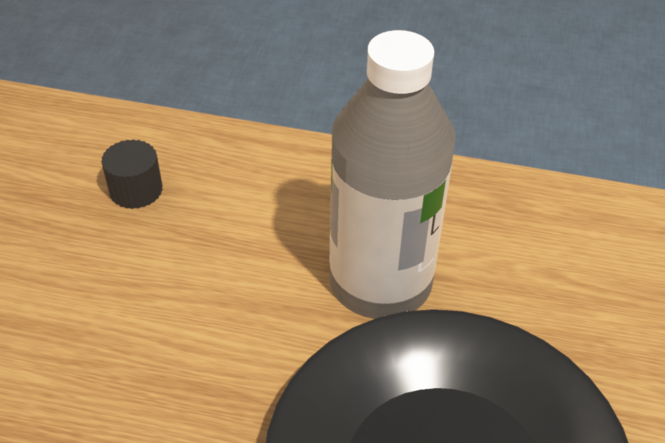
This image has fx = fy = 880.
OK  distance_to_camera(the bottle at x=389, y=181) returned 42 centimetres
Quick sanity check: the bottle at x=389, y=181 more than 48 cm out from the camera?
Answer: no
